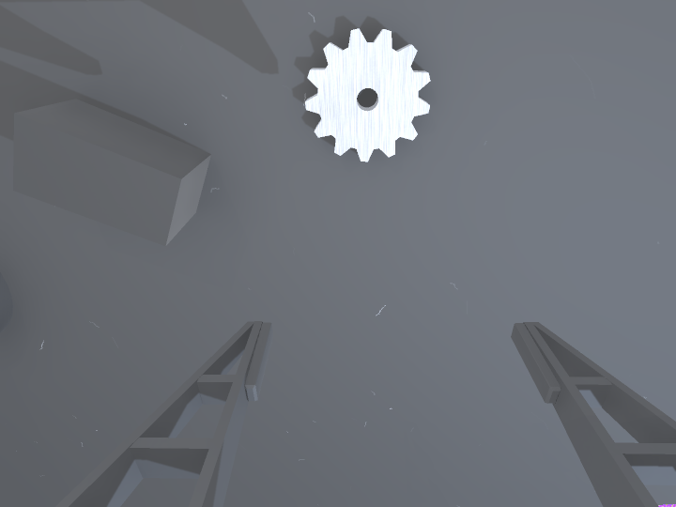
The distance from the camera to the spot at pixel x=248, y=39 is 16.2cm.
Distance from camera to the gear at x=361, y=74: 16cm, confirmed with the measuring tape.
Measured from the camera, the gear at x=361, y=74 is 16cm away.
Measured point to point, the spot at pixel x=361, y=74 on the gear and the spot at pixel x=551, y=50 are 7.8cm apart.
